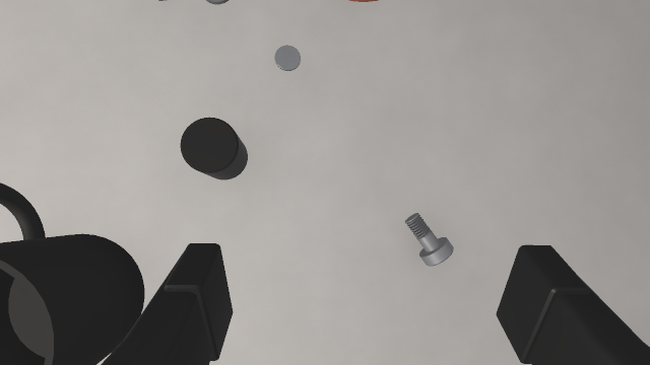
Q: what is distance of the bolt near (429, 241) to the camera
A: Around 23.4 cm
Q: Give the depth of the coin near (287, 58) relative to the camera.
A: Around 24.9 cm
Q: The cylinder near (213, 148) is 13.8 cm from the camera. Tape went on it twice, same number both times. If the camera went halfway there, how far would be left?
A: 6.9 cm
